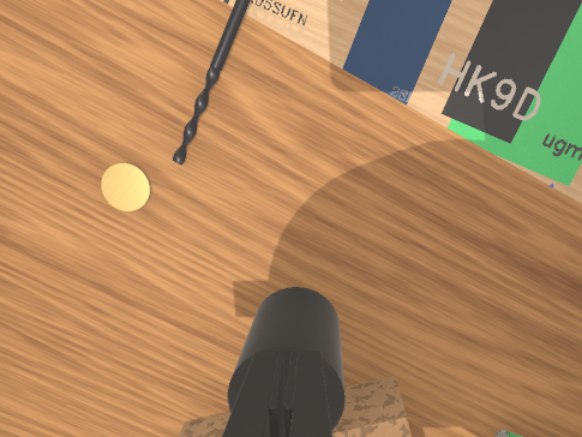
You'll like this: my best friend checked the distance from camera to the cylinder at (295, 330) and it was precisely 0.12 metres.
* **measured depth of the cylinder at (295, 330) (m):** 0.12
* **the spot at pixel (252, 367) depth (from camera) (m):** 0.09
